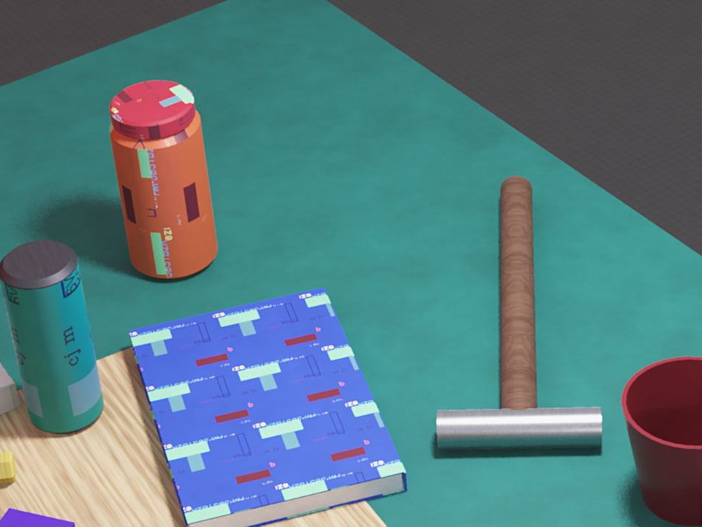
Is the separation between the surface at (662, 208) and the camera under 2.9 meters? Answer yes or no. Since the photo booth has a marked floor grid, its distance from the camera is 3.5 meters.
no
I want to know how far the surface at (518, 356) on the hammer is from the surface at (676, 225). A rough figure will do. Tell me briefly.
Straight line: 1.9 meters.
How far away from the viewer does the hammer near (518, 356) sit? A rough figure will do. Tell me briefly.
It's 1.6 meters away.
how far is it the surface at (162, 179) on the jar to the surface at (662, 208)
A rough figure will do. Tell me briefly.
1.9 meters
